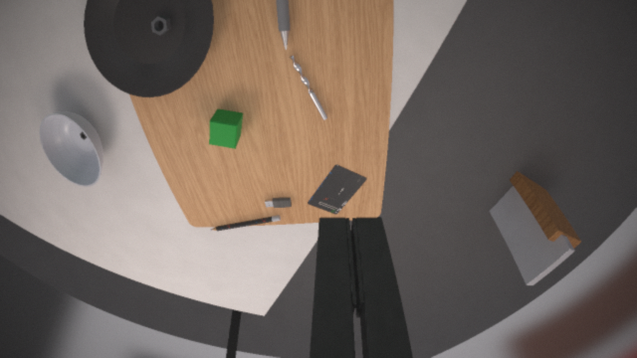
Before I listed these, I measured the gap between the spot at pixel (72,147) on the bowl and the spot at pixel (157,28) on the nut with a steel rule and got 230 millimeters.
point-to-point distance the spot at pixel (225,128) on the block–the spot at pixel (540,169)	1648 millimeters
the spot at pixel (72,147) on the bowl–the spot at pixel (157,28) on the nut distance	230 millimeters
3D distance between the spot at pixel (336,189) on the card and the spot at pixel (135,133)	257 millimeters
